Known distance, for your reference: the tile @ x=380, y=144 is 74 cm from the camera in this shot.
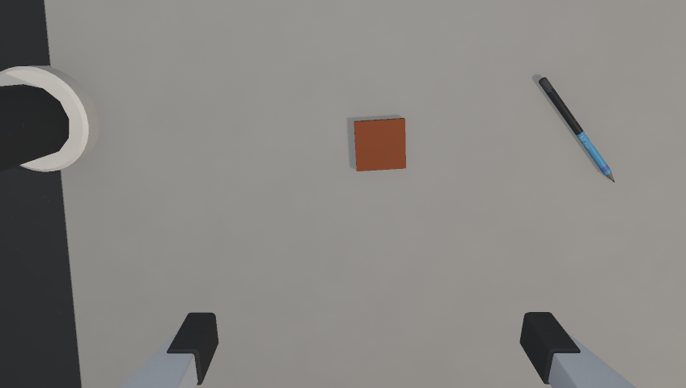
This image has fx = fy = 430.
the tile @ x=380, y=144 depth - 74 cm
